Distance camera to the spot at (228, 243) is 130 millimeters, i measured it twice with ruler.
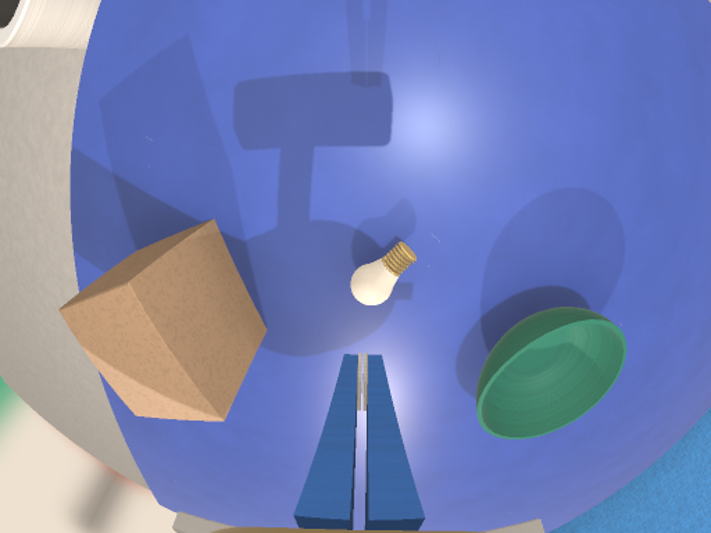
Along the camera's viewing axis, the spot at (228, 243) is 130 millimeters out.
